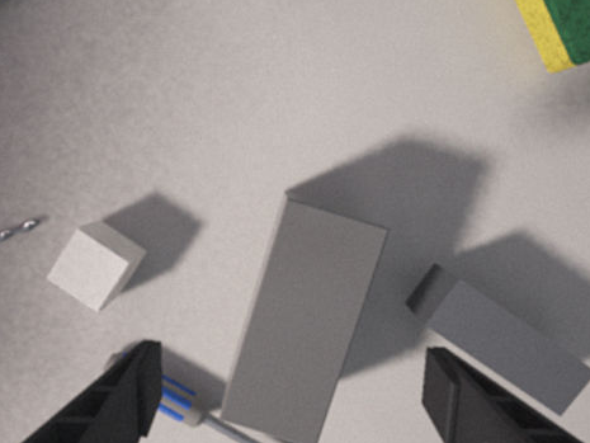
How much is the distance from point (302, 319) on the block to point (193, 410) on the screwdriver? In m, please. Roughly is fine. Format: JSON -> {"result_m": 0.09}
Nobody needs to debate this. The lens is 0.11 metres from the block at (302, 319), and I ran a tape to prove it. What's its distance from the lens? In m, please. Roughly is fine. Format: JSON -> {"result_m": 0.11}
